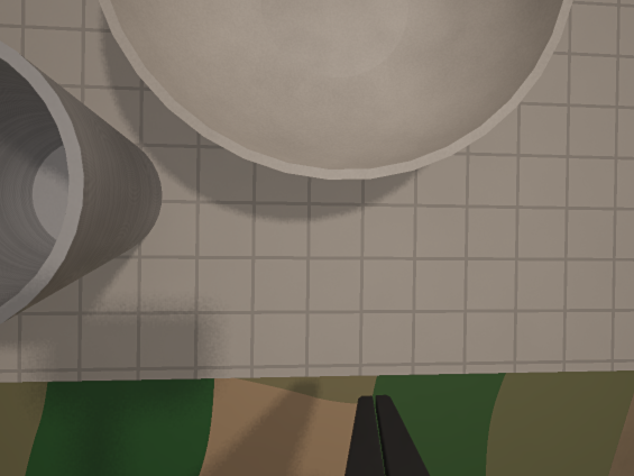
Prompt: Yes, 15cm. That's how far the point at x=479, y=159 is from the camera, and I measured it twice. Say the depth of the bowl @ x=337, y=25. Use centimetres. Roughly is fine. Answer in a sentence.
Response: The camera depth at the bowl @ x=337, y=25 is 14cm.

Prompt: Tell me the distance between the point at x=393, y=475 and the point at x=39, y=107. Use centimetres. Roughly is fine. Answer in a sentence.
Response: Between the point at x=393, y=475 and the point at x=39, y=107, the distance is 13cm.

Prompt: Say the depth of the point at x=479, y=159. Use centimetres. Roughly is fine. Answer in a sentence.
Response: The point at x=479, y=159 sits 15cm from the camera.

